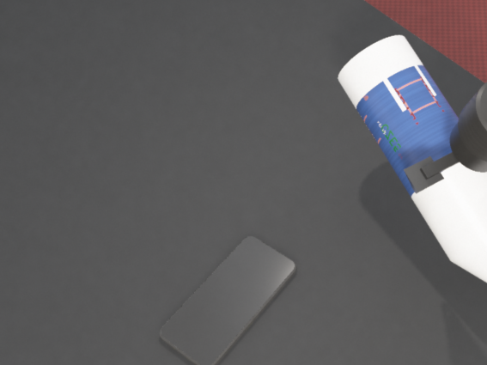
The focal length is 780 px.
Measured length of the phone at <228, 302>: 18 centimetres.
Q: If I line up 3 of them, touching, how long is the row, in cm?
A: 54
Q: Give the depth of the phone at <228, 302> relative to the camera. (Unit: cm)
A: 99.2
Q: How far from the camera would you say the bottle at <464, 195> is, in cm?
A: 91.1
